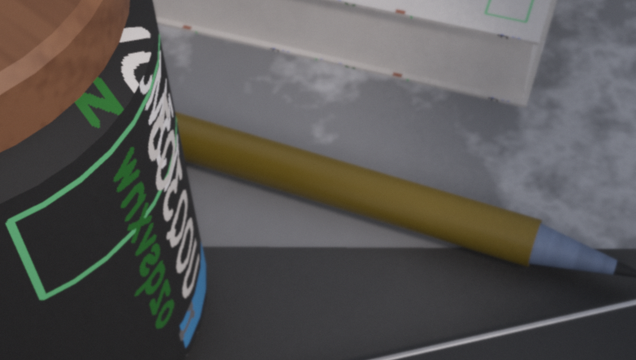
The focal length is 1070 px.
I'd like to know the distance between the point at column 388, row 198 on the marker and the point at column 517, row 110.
5.4 centimetres
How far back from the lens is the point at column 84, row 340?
20.5 centimetres
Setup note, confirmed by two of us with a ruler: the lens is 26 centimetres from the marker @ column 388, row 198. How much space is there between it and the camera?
26 centimetres
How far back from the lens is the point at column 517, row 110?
29.1 centimetres
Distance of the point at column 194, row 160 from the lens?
27.5 centimetres
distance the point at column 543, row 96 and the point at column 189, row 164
9.8 centimetres
